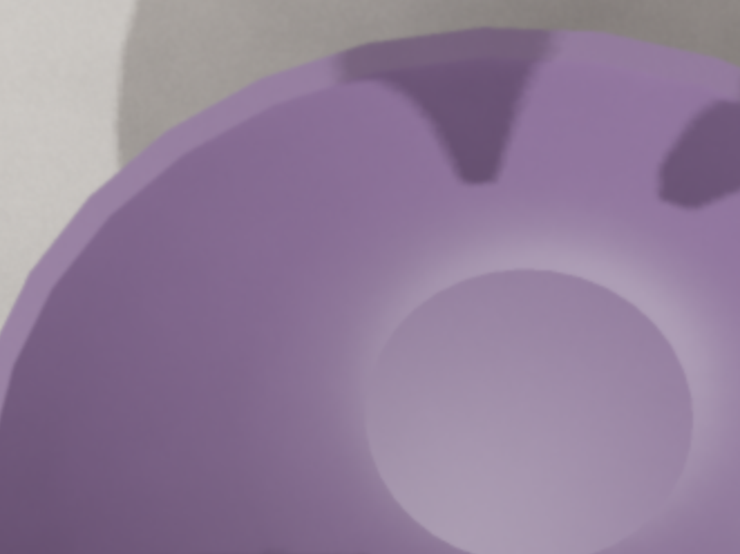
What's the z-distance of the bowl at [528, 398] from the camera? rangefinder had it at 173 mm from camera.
173 mm.
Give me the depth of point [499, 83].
Approximately 131 mm.
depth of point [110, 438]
Approximately 158 mm.
